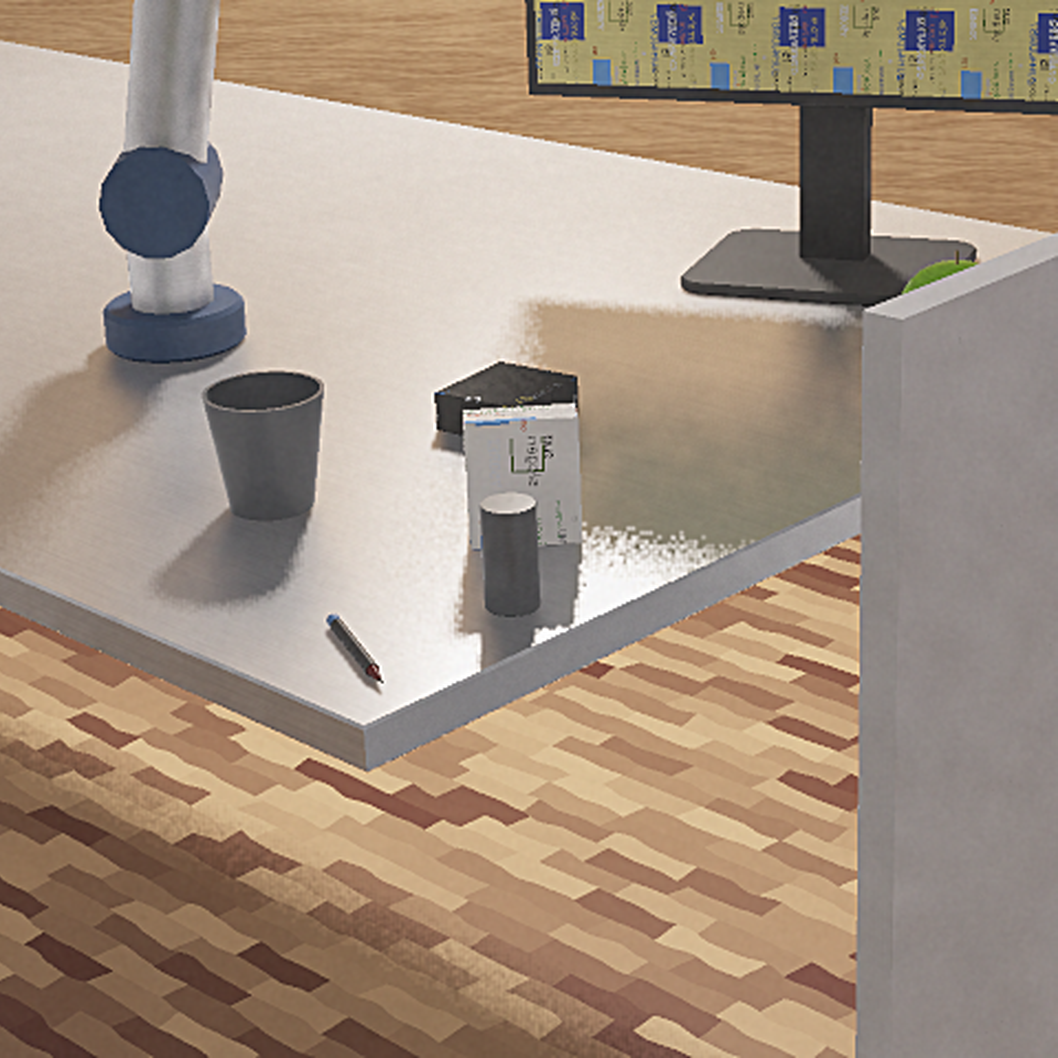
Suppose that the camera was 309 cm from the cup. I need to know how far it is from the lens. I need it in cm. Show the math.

Distance from the camera ≈ 309.0 cm (given)
There's nothing to calculate: the depth is 309.0 cm.
